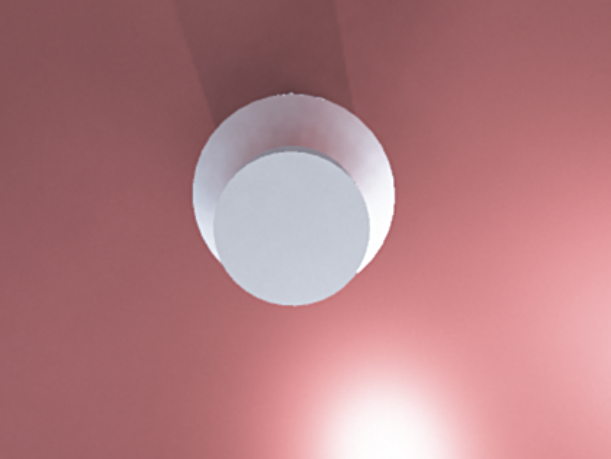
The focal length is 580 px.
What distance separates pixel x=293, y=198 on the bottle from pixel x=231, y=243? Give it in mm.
roughly 15 mm
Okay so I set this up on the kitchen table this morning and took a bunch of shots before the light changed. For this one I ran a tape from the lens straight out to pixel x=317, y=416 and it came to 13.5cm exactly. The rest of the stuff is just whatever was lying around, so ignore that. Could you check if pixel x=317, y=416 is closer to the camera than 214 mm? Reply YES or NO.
YES
